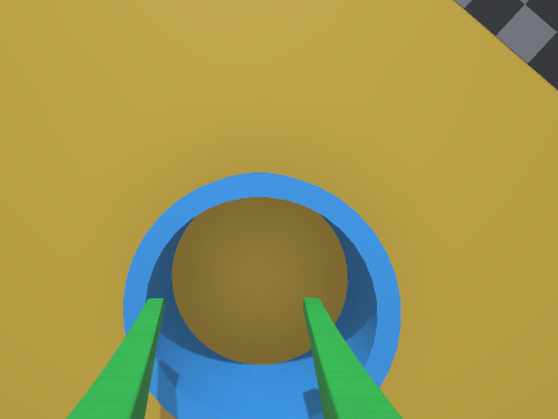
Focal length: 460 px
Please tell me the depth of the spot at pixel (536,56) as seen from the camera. Approx. 0.198 metres.
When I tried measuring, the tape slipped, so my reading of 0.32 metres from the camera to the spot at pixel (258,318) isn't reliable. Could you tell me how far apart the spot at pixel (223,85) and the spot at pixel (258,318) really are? Approx. 0.102 metres.
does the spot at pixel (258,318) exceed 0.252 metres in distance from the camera No.
